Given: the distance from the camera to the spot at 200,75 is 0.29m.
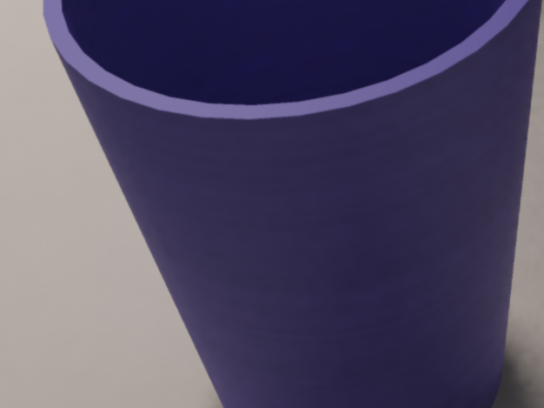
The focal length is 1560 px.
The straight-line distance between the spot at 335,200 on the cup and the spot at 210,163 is 0.019m.
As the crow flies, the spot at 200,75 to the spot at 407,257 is 0.066m.
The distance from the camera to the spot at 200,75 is 0.29m.
